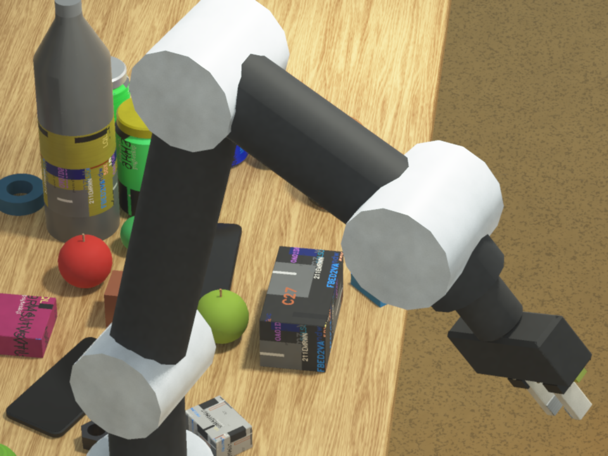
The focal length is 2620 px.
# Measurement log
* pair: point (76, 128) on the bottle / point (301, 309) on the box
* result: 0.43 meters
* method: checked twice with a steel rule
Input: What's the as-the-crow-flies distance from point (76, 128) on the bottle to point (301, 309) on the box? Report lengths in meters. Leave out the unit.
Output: 0.43
